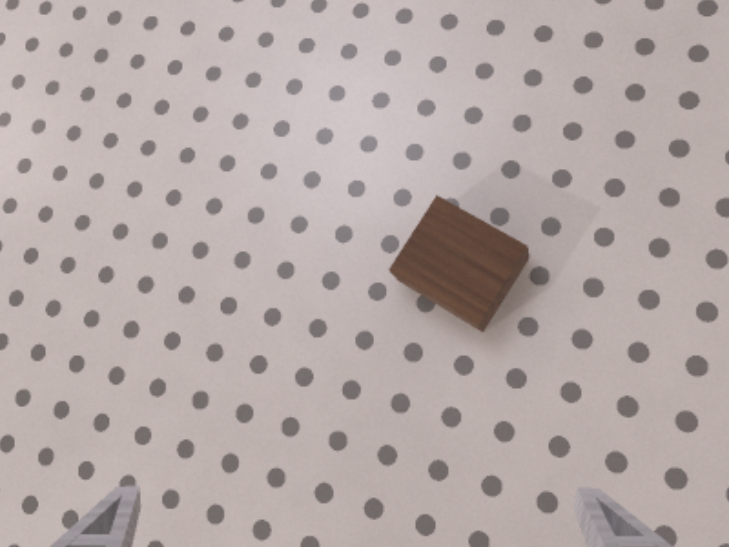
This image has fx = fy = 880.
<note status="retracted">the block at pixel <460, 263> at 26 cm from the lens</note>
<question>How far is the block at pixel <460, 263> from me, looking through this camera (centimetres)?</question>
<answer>That's 29 cm.</answer>
